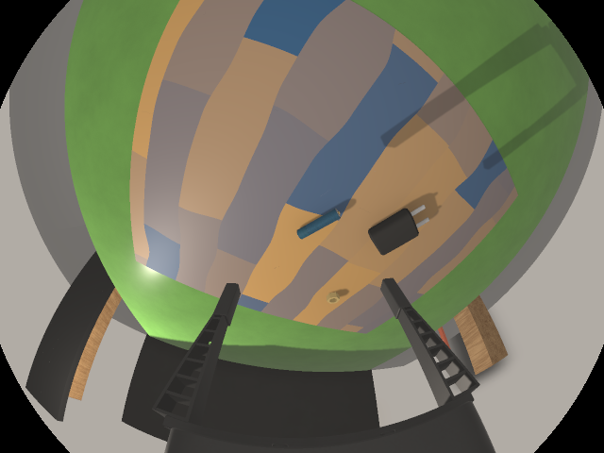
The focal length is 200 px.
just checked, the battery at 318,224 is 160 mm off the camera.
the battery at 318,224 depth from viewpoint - 160 mm
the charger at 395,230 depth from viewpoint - 156 mm
